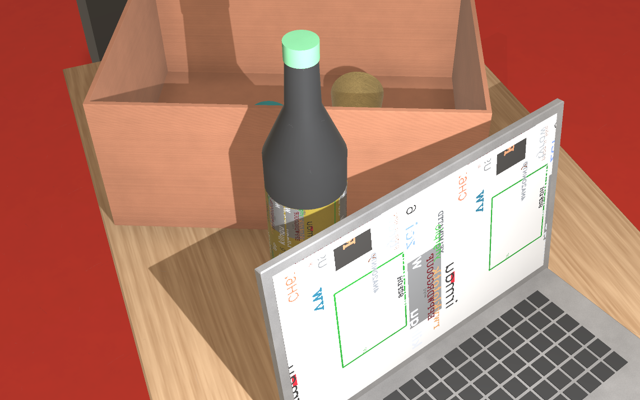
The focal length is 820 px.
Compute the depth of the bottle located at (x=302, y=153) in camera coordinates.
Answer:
695 millimeters
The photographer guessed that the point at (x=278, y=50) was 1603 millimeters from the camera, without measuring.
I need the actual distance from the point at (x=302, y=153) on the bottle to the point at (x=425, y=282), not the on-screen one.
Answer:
159 millimeters
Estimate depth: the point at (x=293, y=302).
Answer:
631 millimeters
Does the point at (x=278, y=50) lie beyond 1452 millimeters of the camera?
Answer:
No
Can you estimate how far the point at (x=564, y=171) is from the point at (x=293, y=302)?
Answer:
483 millimeters
